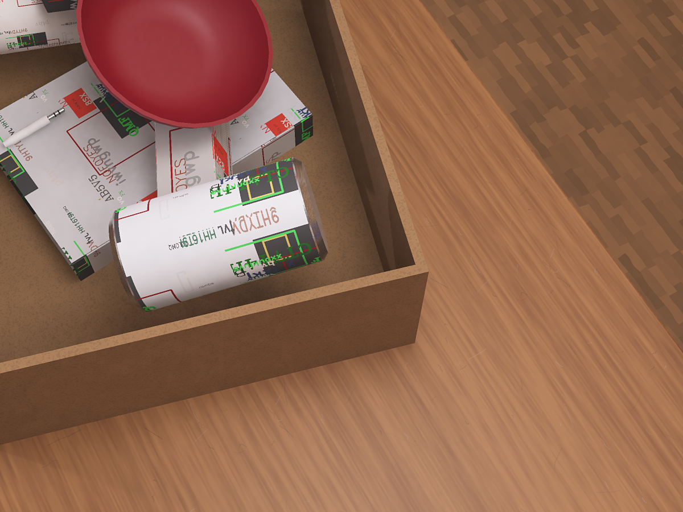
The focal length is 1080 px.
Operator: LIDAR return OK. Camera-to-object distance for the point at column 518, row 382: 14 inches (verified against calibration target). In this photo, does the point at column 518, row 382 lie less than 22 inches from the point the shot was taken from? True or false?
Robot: True.
